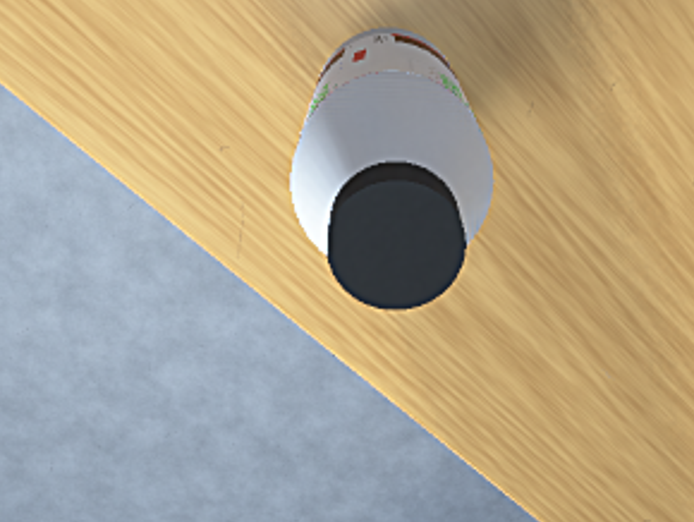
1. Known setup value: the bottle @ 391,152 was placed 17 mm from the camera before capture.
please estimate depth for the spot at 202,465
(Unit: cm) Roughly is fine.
141 centimeters
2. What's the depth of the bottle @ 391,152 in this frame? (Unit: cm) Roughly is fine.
It looks closer to 17 centimeters, so I'd double-check that 17 mm.
